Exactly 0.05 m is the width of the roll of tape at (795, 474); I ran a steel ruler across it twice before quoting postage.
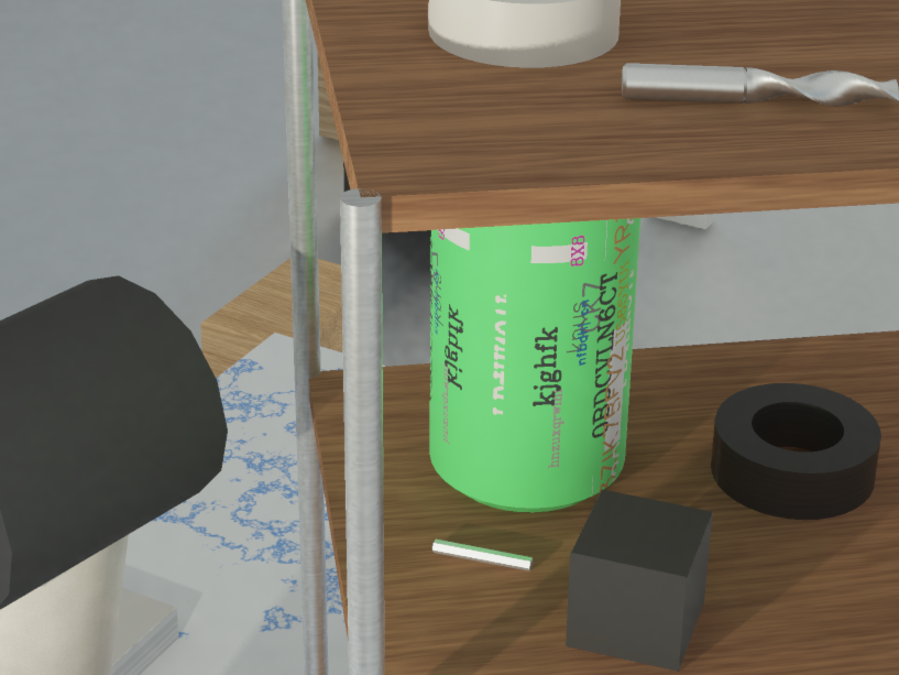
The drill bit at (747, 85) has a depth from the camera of 0.46 m.
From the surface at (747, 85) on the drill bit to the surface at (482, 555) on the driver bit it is 0.17 m.
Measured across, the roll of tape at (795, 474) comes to 0.05 m.
